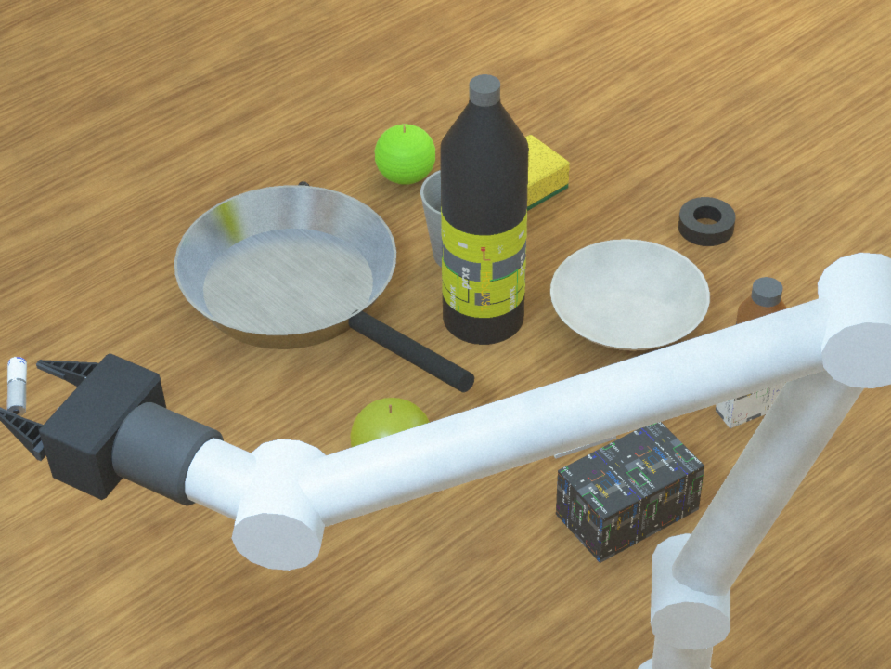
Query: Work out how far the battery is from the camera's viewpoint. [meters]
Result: 1.43
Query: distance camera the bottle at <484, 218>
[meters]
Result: 1.86
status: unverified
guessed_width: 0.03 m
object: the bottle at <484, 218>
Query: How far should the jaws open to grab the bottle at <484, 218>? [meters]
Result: 0.09
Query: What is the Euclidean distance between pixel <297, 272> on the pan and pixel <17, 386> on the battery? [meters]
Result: 0.66
